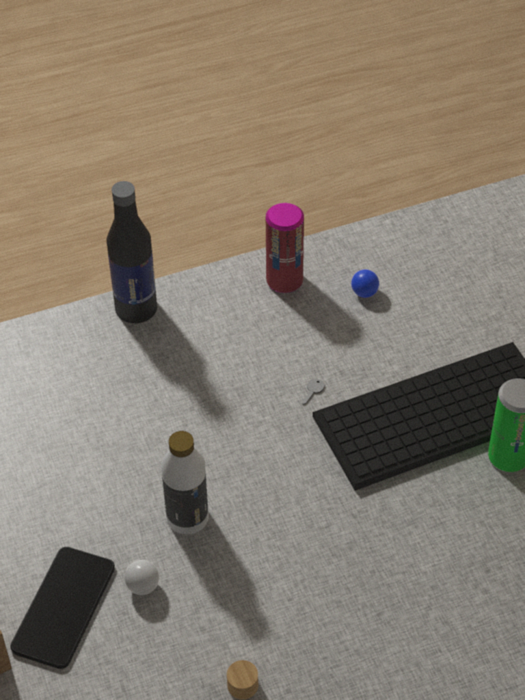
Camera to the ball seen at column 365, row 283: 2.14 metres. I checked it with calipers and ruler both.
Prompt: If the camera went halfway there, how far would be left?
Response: 1.07 metres

